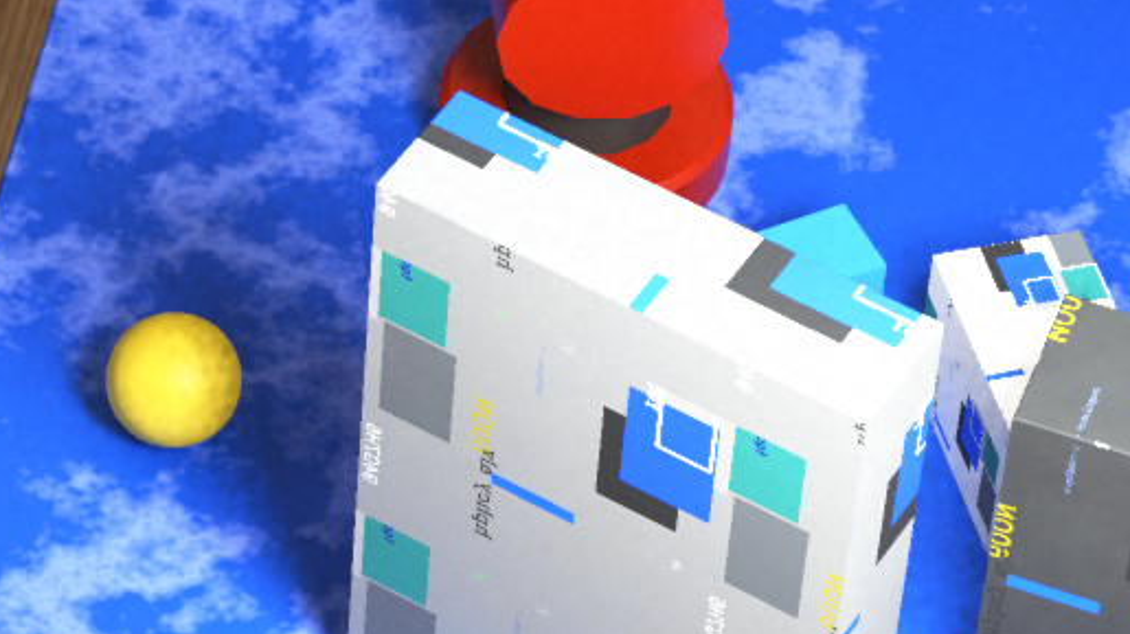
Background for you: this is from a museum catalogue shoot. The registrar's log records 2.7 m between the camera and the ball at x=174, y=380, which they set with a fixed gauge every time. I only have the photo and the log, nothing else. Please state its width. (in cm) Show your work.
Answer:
Depth ~ 270.0 cm (your figure)
Endpoints: (106, 379), (240, 379)
Size in the image = 240 - 106 = 134 px
Focal length ~ 6550 px
Real size = depth * size in the image / focal length = 270.0 * 134 / 6550 = 5.5 cm
